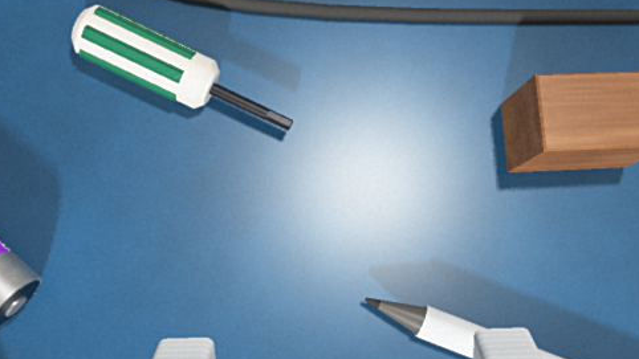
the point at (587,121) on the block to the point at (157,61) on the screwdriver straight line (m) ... 0.16
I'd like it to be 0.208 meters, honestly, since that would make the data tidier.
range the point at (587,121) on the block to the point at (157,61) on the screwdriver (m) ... 0.16
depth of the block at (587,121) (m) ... 0.276
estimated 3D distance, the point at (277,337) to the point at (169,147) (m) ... 0.085
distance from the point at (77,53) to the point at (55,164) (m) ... 0.046
